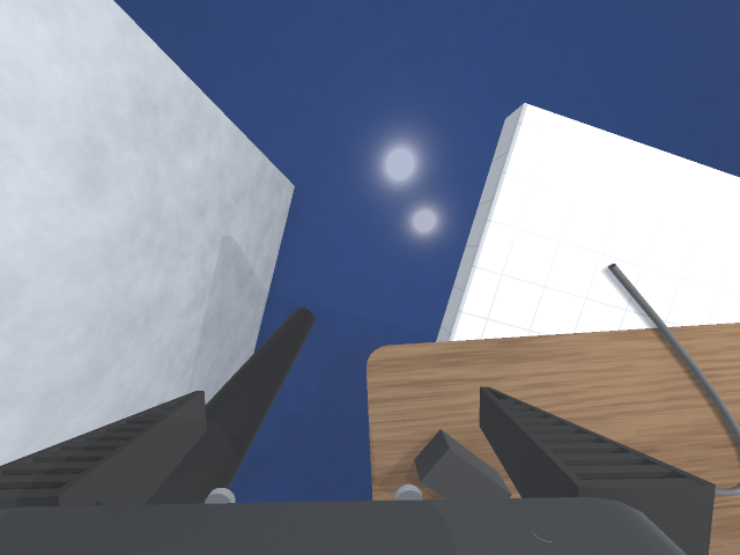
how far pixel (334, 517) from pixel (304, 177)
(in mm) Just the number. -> 1001
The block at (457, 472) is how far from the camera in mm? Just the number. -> 204
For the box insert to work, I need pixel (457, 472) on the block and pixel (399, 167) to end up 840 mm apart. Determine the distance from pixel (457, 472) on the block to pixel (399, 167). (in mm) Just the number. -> 921
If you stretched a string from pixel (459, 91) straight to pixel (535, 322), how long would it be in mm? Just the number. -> 1003
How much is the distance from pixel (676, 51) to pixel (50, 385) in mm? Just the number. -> 1815
